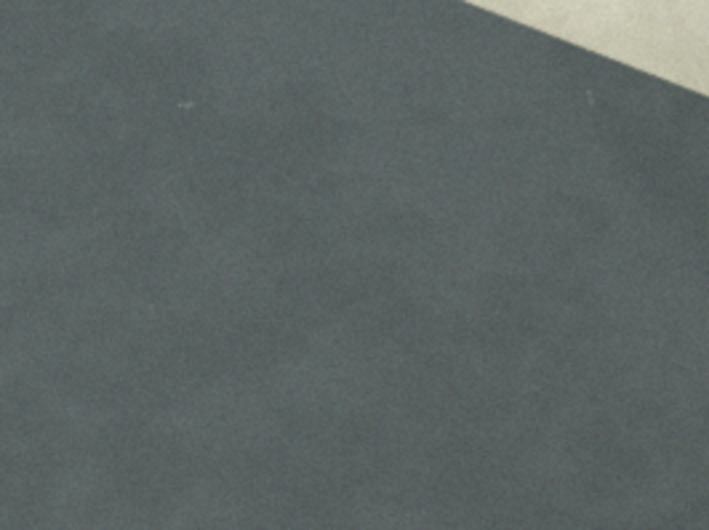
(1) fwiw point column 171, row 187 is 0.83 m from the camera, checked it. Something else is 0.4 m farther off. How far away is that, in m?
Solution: 1.23 m
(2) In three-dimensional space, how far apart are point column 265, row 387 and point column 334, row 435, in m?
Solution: 0.02 m
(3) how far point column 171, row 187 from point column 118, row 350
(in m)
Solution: 0.054 m
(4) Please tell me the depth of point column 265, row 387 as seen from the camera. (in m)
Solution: 0.786 m
